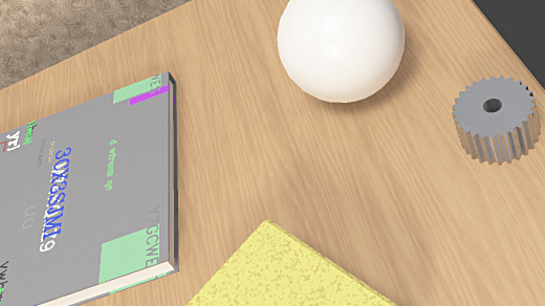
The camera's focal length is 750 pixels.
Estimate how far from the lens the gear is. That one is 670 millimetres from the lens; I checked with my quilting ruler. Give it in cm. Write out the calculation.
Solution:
Distance ≈ 67.0 cm (given)
So the depth is 67.0 cm.
